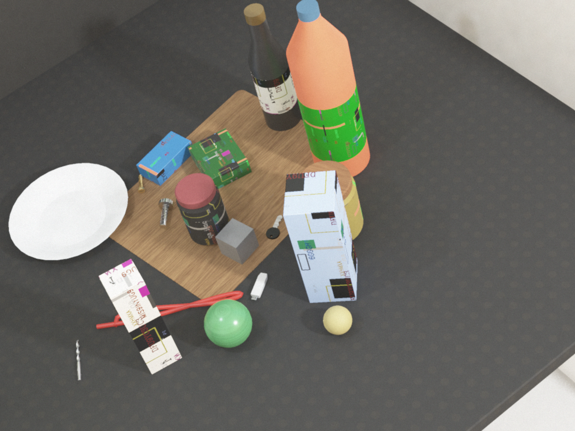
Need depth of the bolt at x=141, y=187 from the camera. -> 1.76 meters.
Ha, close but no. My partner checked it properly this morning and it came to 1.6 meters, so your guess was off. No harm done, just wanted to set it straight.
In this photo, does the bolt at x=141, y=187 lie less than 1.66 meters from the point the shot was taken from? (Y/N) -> Y.
